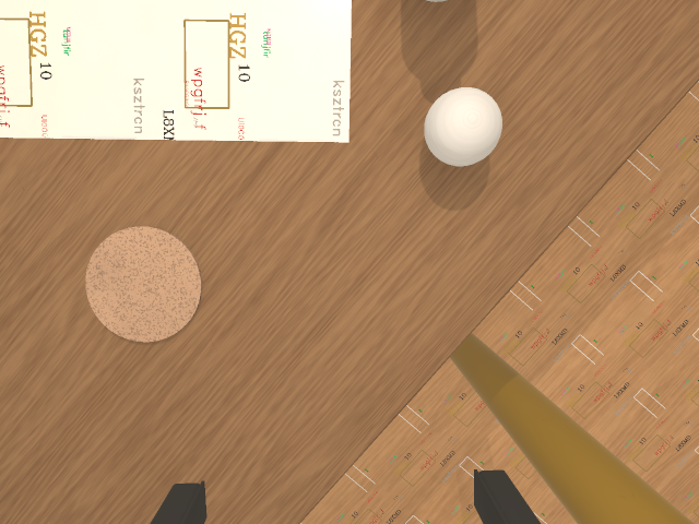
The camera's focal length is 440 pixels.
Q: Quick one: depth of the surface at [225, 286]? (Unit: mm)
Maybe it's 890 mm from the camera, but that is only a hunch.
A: 370
